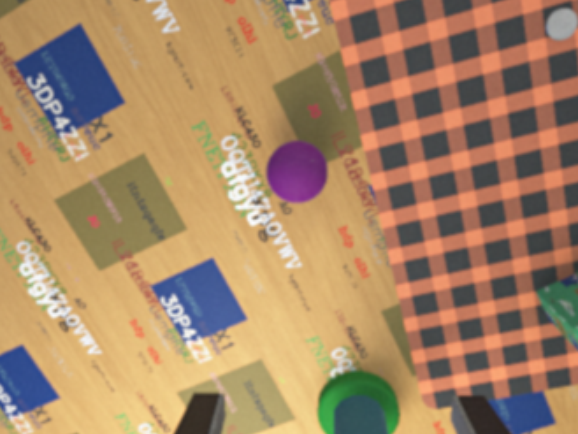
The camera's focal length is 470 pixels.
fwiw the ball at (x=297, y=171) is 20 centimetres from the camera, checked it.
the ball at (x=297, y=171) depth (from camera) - 20 centimetres.
